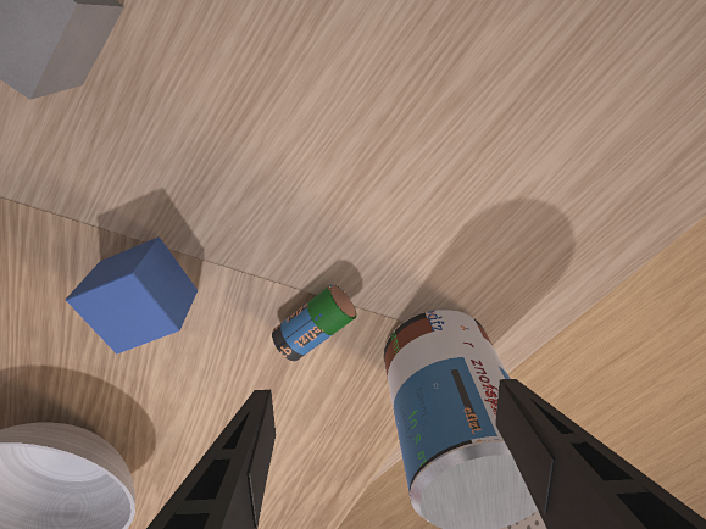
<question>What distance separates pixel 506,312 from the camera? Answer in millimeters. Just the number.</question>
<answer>289</answer>
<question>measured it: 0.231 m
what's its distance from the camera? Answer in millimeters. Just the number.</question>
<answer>231</answer>
